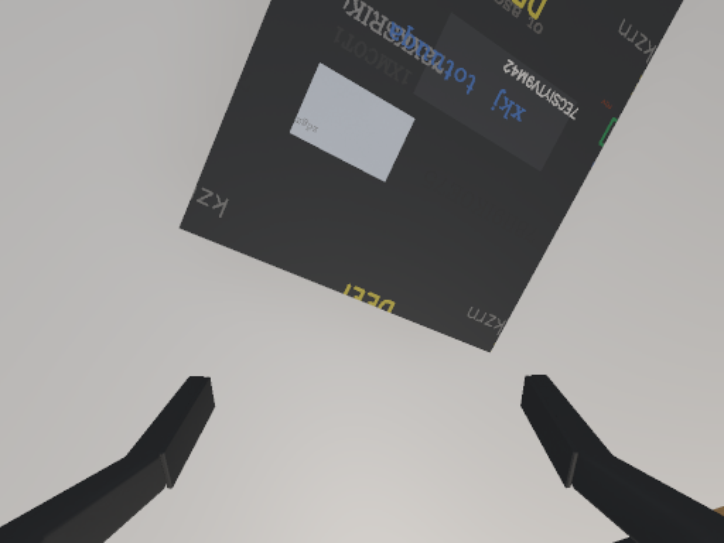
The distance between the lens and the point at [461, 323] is 159 mm.
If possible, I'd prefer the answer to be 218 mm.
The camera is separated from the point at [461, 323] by 159 mm.
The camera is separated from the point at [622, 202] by 200 mm.
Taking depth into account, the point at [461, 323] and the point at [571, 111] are 89 mm apart.
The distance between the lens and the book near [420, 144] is 138 mm.
